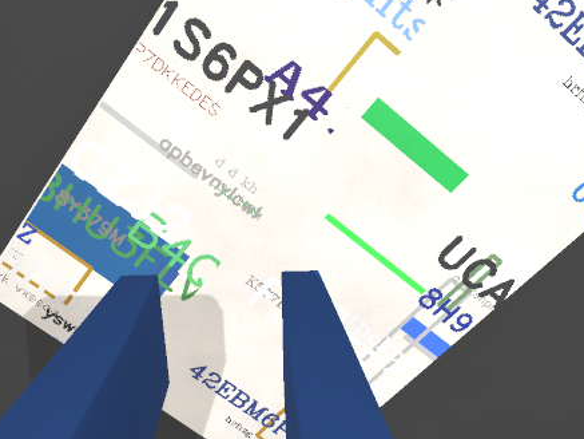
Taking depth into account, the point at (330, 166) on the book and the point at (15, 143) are 4.7 inches apart.
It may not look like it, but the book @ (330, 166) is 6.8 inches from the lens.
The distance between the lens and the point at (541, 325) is 7.9 inches.
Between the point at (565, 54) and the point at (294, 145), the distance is 3.4 inches.
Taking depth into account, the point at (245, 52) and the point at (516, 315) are 5.5 inches apart.
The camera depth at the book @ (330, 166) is 6.8 inches.
